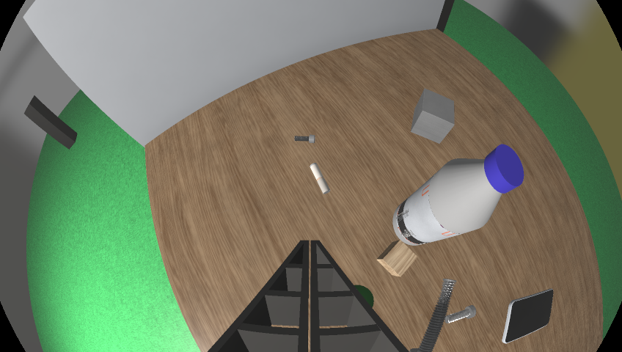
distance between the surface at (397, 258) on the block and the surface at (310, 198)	5 in
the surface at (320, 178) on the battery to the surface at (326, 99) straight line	6 in
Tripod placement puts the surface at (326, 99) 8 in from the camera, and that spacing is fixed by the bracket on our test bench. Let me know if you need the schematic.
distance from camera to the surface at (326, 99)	8 in
